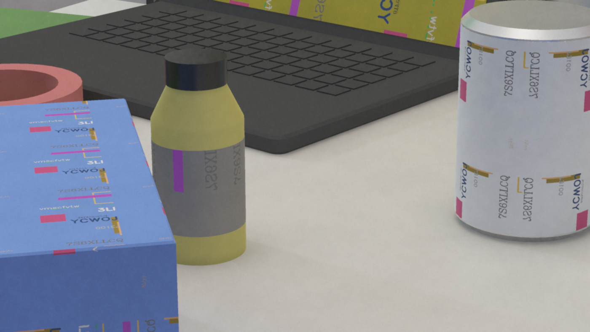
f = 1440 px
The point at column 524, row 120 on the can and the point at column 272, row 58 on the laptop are 0.35 metres apart.
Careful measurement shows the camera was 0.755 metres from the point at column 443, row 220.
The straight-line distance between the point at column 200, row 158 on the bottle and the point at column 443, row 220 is 0.147 metres.
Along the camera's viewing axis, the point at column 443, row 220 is 0.755 metres out.
